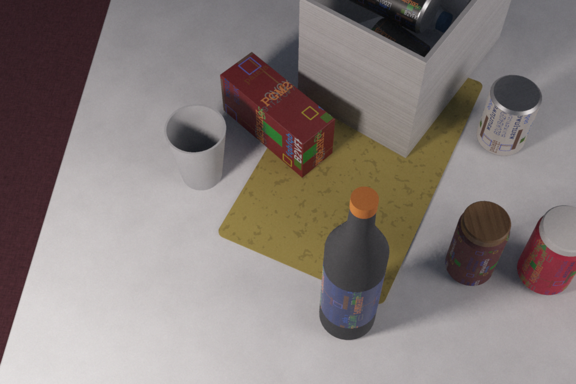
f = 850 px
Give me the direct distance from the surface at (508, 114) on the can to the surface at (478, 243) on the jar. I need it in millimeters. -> 227 millimetres
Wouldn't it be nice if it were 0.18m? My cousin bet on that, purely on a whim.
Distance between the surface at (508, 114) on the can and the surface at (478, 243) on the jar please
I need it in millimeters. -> 227 millimetres
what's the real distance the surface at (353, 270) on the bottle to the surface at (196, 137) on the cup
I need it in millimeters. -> 390 millimetres
